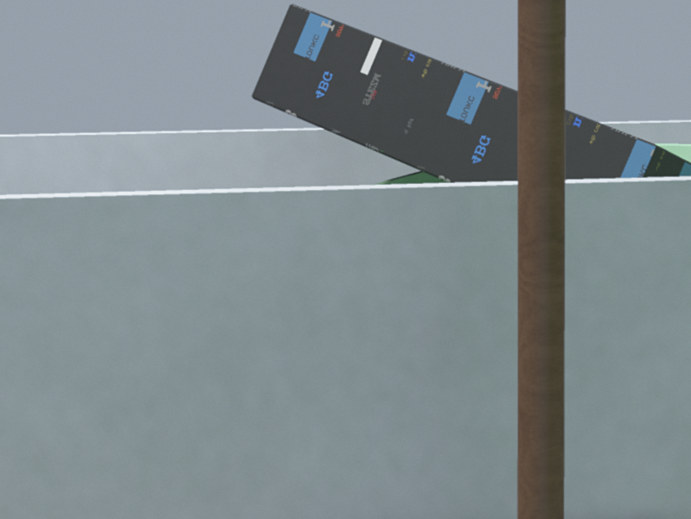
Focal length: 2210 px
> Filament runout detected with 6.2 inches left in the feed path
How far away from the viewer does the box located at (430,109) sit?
33 inches.
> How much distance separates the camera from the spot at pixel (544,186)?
23.5 inches.
